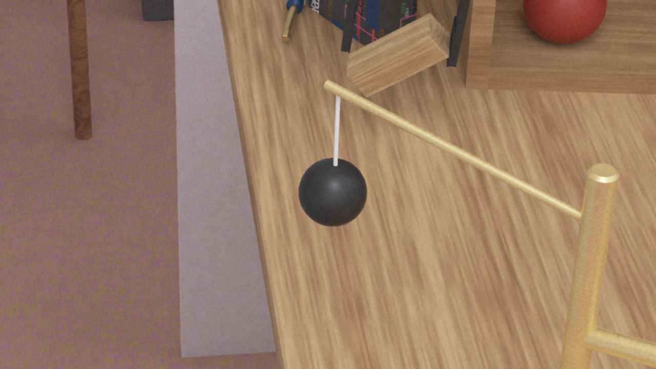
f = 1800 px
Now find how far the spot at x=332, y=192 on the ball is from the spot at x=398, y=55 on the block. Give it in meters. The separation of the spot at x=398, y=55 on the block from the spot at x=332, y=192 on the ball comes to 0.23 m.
0.23 m

